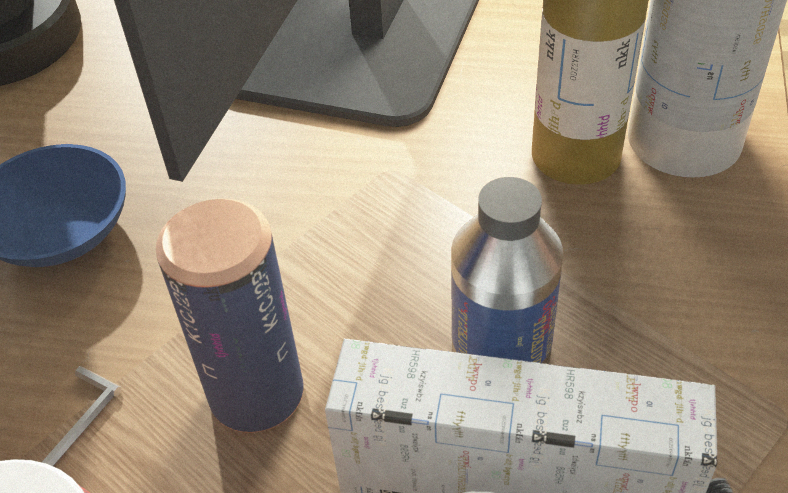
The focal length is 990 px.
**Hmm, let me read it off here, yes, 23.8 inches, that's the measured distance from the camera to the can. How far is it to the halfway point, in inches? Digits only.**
11.9

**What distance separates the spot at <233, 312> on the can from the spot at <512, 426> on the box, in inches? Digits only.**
7.2

